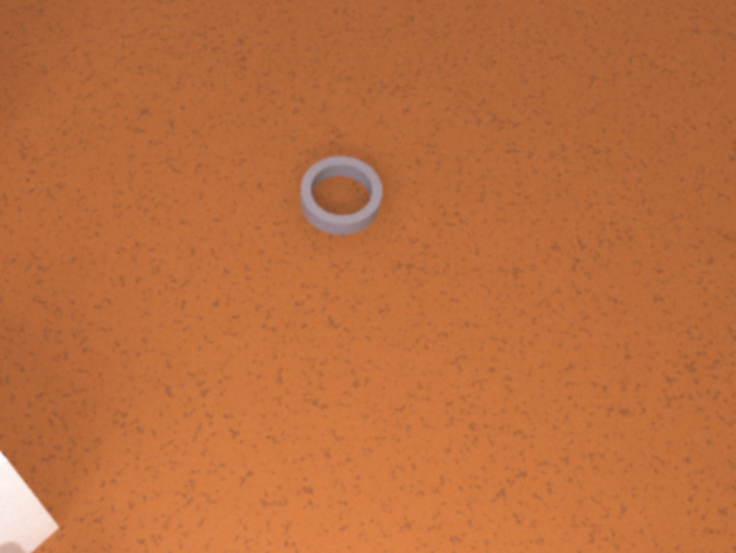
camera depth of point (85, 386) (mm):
1074
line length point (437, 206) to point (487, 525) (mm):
407
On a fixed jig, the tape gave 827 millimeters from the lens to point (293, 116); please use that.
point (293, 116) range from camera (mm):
827
